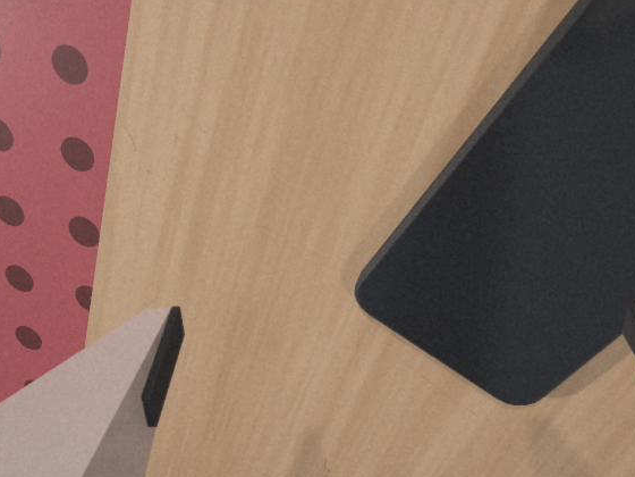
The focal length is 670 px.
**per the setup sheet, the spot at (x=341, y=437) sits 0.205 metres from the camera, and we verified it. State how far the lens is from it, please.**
0.205 metres.

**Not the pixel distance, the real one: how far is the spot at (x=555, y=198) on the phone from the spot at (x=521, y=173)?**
0.009 metres.

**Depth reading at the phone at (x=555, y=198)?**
0.141 metres.

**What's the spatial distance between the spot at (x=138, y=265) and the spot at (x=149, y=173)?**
0.031 metres.

